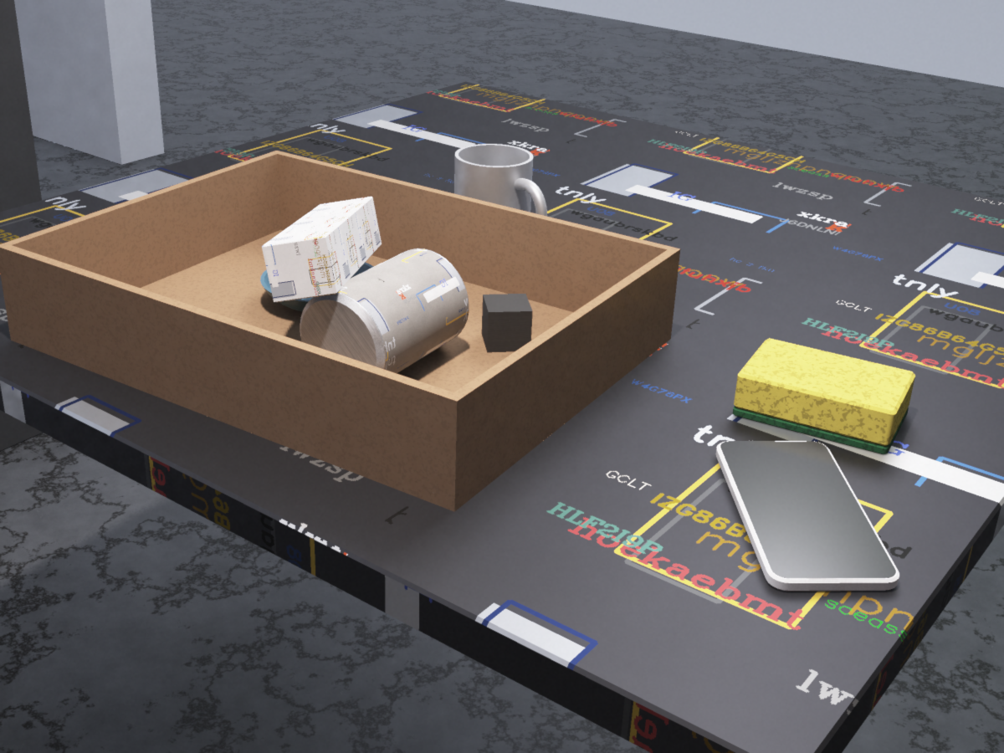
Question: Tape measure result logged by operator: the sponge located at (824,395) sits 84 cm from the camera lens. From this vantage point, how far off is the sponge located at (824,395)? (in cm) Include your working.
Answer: Depth = 84.0 cm, as given
So the depth is 84.0 cm.
